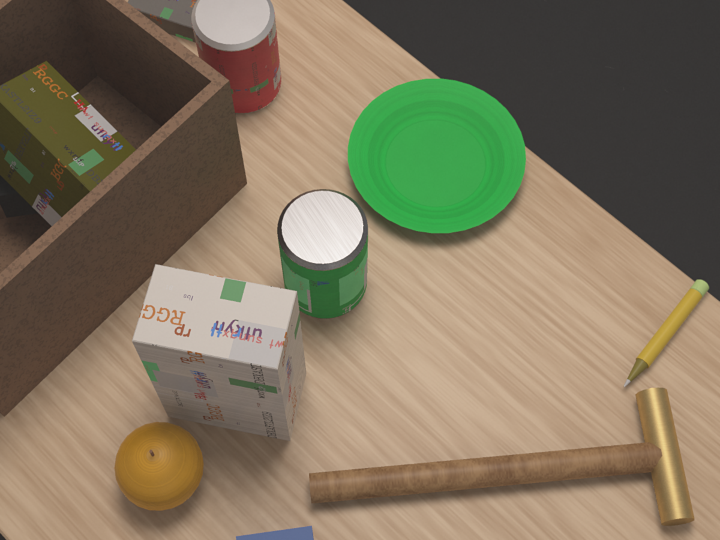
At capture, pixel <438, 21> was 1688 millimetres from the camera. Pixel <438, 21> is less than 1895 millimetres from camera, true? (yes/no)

yes

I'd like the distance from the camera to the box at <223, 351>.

643 millimetres from the camera.

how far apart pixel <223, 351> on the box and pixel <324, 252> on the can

Straight line: 113 millimetres.

